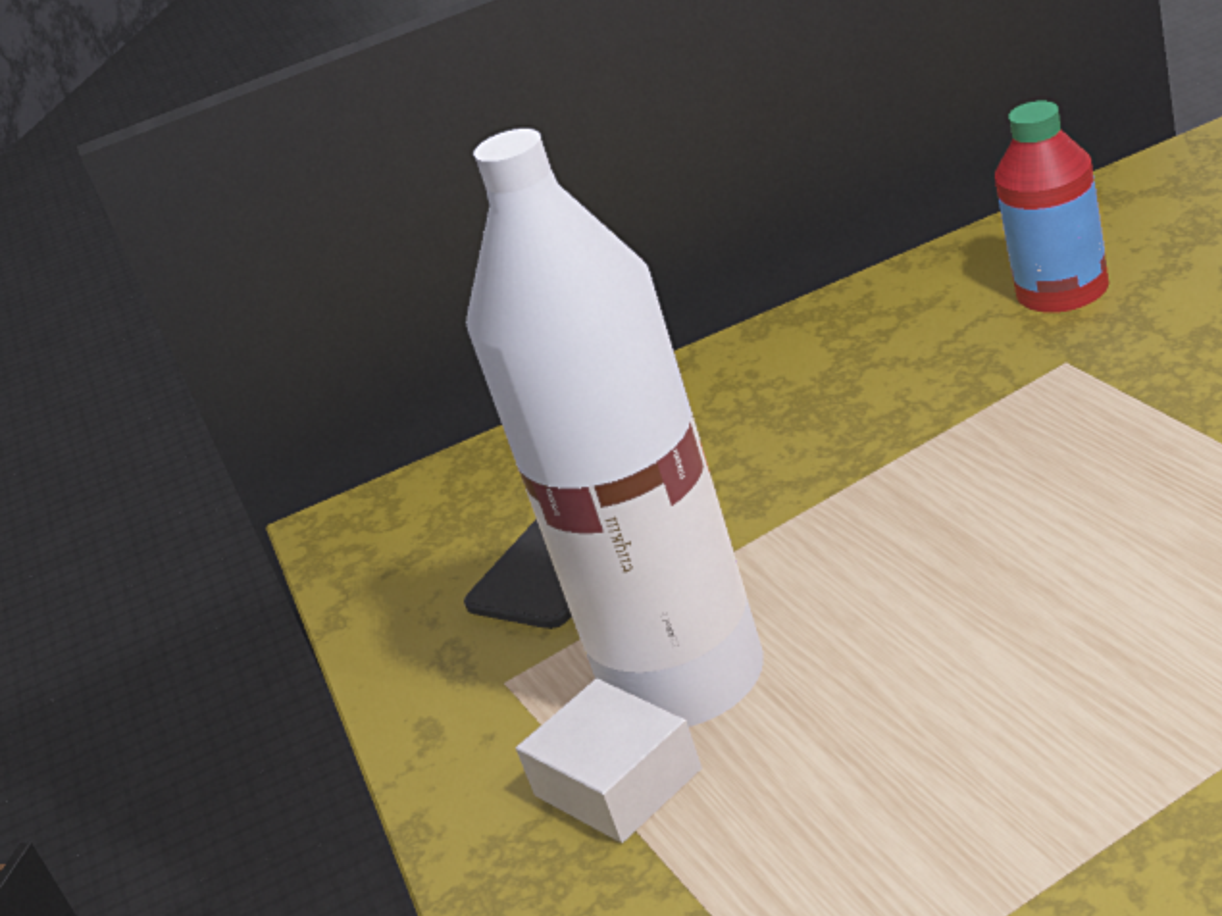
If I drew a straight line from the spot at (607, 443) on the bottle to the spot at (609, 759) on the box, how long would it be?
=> It's about 15.5 cm.
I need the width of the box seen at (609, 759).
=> Maybe 7 cm.
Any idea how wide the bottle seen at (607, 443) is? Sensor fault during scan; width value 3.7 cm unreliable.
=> Roughly 8.5 cm.
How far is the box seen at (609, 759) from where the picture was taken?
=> 91.5 cm, roughly.
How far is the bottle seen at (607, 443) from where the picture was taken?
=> It's 88 cm away.
